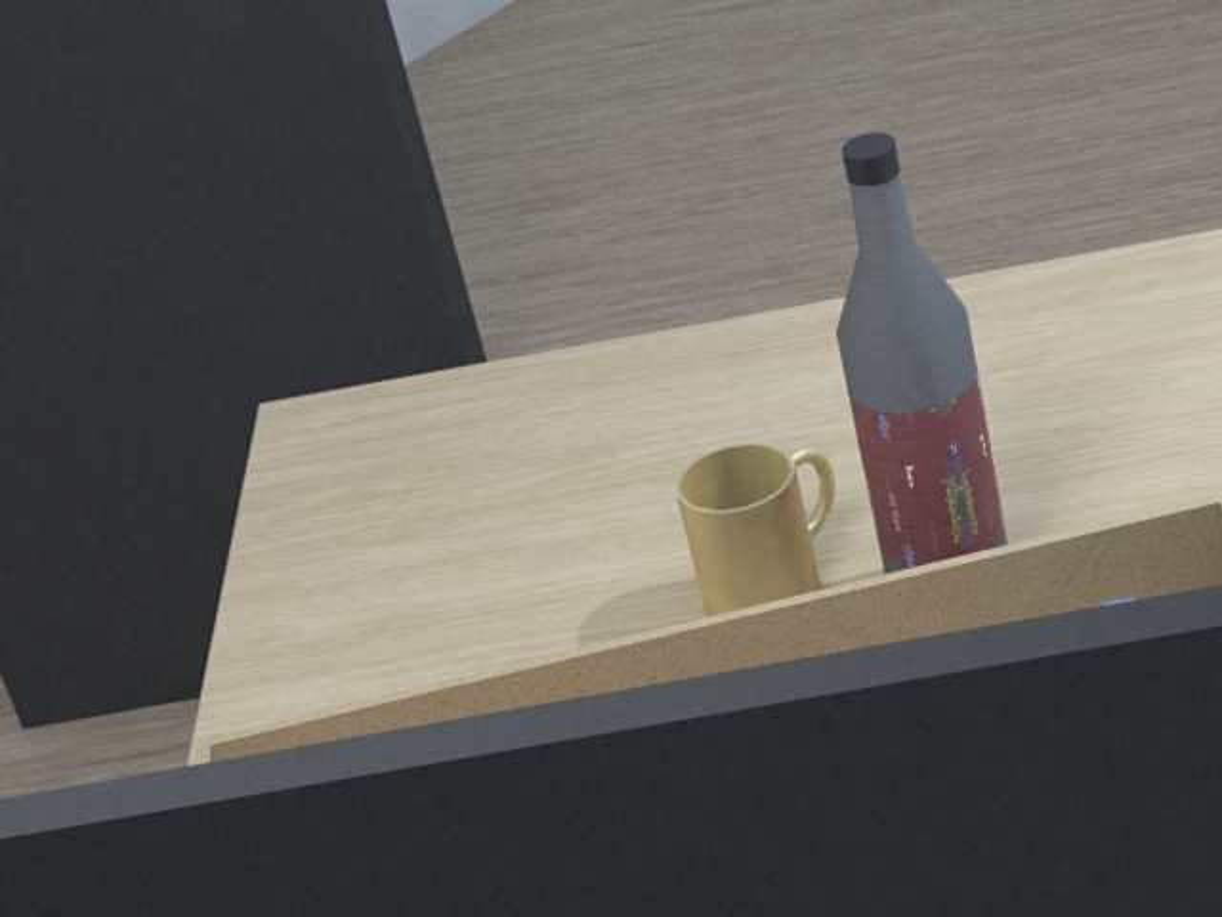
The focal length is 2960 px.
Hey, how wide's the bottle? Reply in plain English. My estimate is 0.07 m.
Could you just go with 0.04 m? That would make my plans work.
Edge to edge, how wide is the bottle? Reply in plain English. I'd say 0.07 m.
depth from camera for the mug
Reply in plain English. The depth is 1.74 m.
